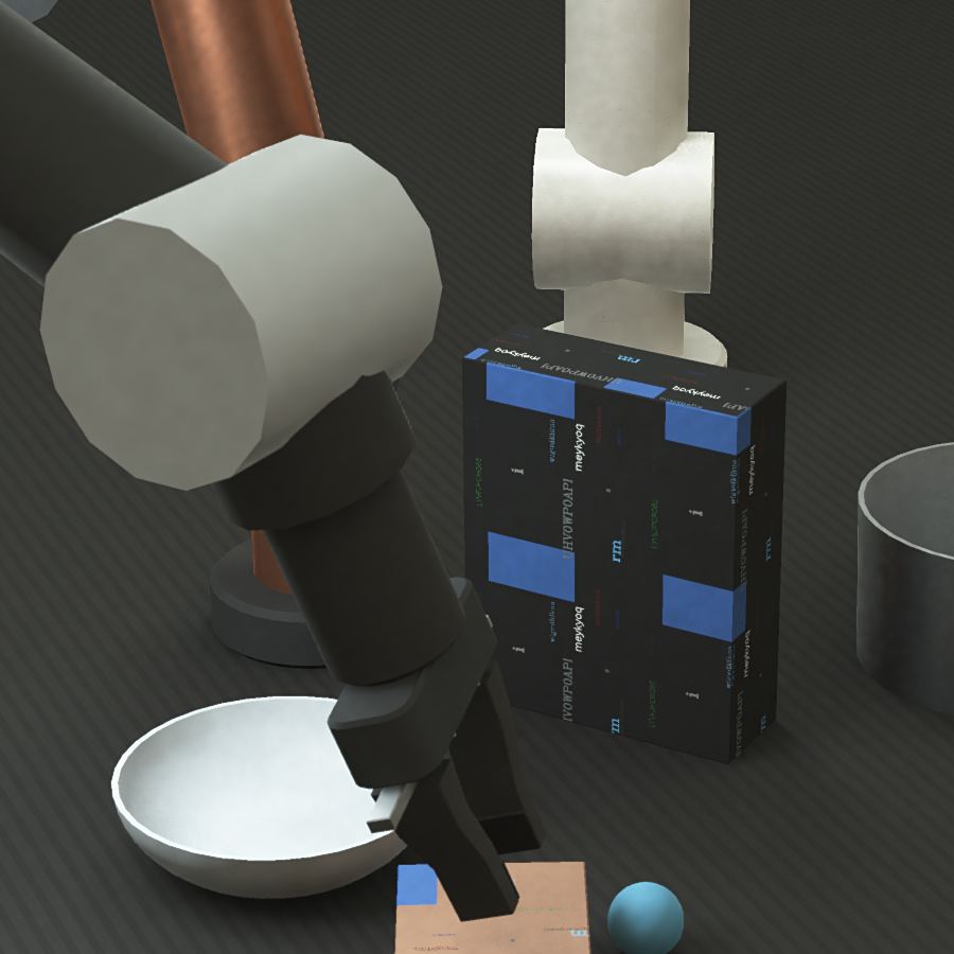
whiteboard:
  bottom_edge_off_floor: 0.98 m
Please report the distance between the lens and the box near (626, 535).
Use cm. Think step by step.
Actual size ≈ 17.3 cm
Edges: (464, 538), (781, 548)
Size in the image = √((781 − 464)² + (548 − 538)²) = 317 px
Focal length ≈ 3110 px
Depth = focal length × actual size ÷ size in the image = 3110 × 17.3 ÷ 317 = 169.7 cm
